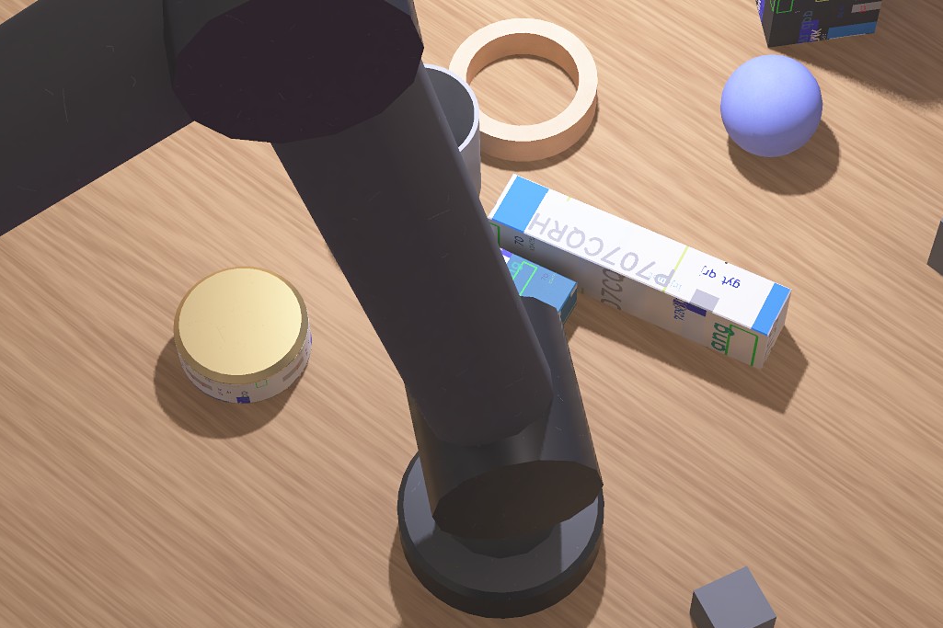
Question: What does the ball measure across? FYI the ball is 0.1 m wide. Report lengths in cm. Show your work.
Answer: Actual size ≈ 10.0 cm, as given
There's nothing to calculate: the width is 10.0 cm.
